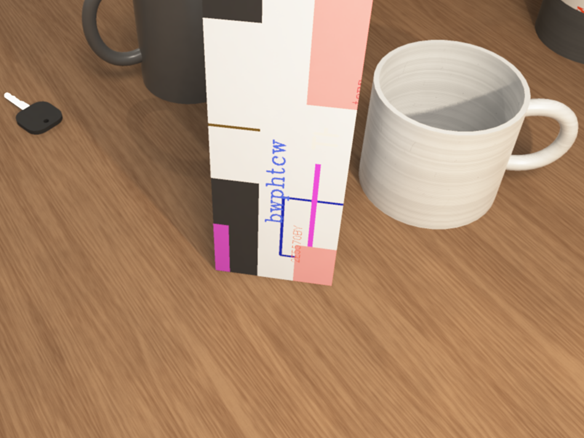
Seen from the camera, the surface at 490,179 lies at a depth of 0.43 meters.
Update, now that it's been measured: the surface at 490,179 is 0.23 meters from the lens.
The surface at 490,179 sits 0.23 meters from the camera.
